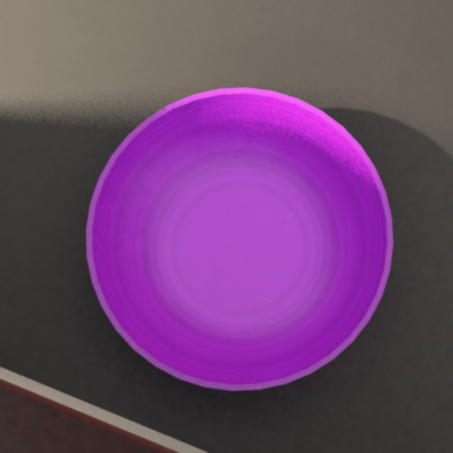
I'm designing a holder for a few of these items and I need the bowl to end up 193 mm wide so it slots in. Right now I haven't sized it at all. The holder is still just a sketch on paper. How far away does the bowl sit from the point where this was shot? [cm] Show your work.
Physical size ≈ 16.1 cm
Opposite edges: (104, 169), (374, 309)
Size in the image = √((374 - 104)² + (309 - 169)²) = 304 px
Focal length ≈ 1710 px
Distance from the camera = focal length × physical size / size in the image = 1710 × 16.1 / 304 = 90.6 cm
